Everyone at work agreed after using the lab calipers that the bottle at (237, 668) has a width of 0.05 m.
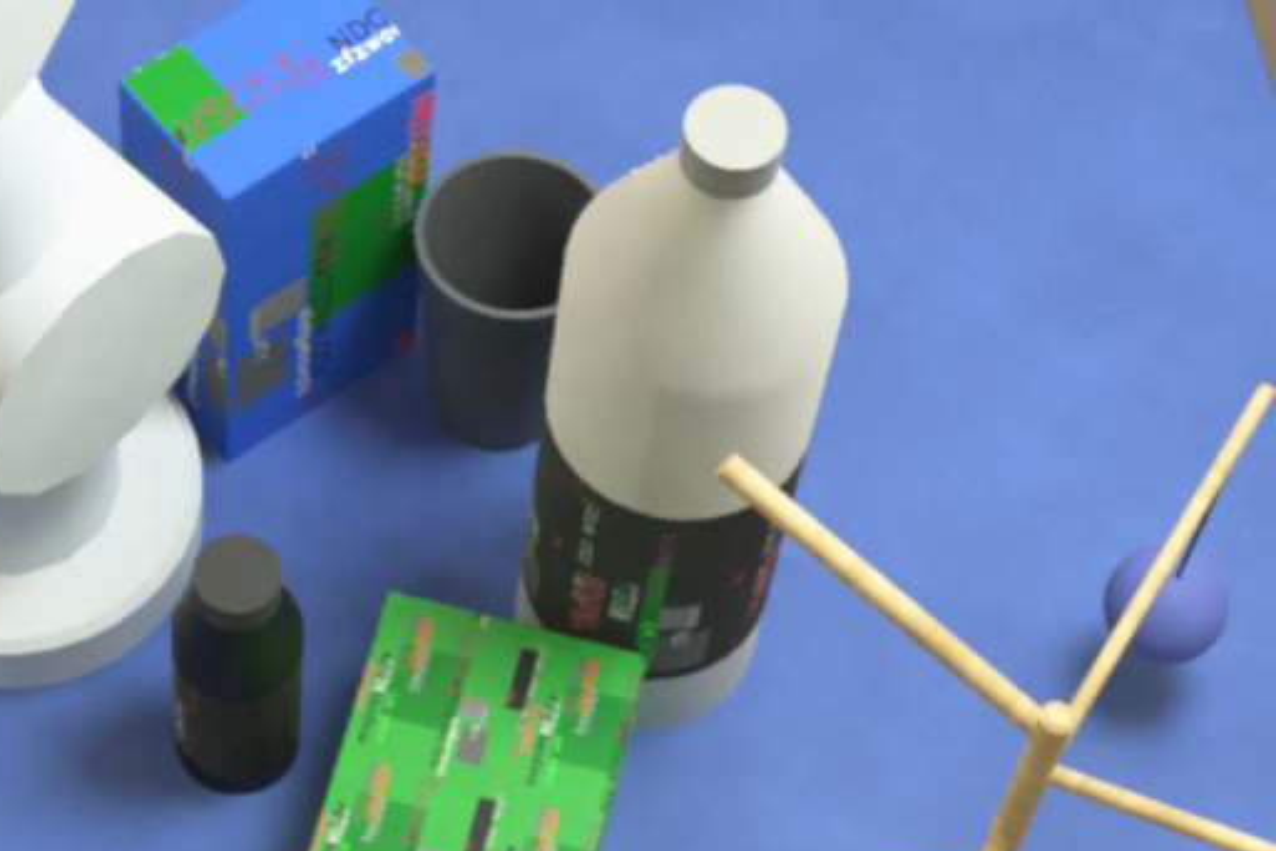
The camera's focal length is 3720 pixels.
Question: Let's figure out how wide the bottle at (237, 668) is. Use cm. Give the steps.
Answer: True span ≈ 5.0 cm (as stated)
There's nothing to calculate: the width is 5.0 cm.
